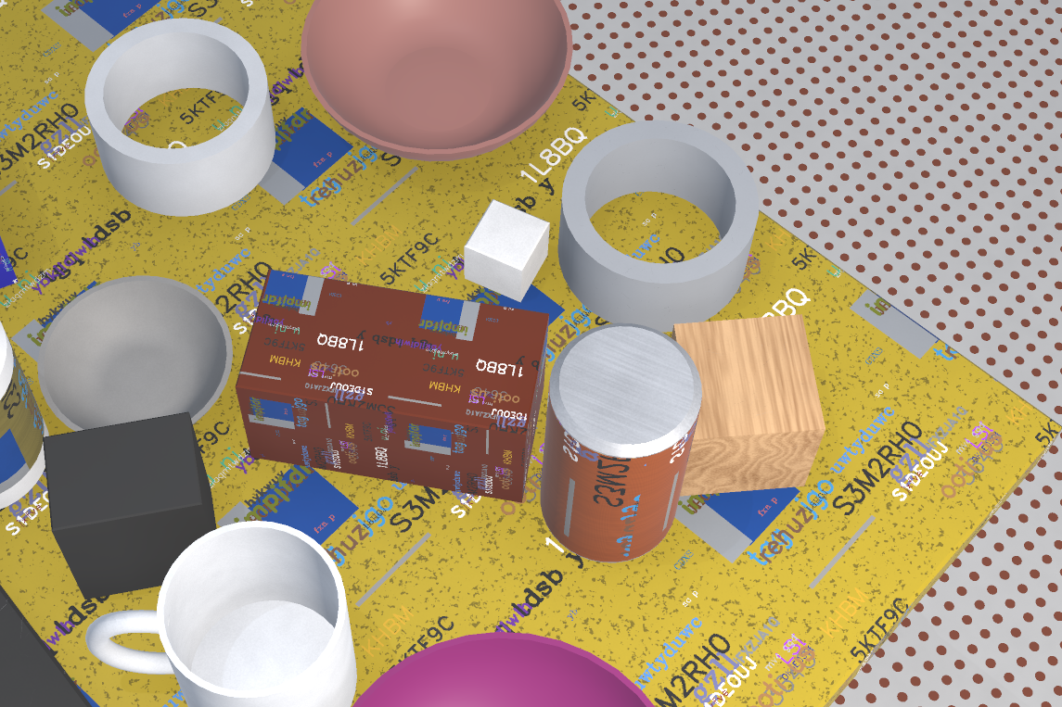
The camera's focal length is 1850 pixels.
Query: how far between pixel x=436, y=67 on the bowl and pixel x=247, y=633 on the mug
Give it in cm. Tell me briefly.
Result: roughly 34.4 cm
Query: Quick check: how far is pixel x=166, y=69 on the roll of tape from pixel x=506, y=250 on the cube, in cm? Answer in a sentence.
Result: My estimate is 22.3 cm.
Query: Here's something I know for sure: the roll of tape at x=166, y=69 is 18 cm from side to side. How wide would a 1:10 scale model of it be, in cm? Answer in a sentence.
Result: Going by the figure you gave, it's 1.8 cm.
